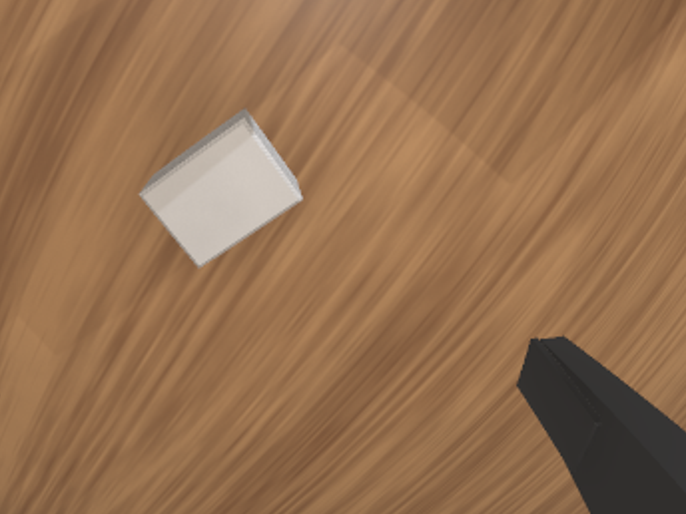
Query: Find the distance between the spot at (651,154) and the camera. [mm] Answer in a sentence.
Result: In camera coordinates, the spot at (651,154) has a depth of 238 mm.
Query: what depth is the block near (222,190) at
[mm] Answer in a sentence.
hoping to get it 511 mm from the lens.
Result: The block near (222,190) sits 176 mm from the camera.
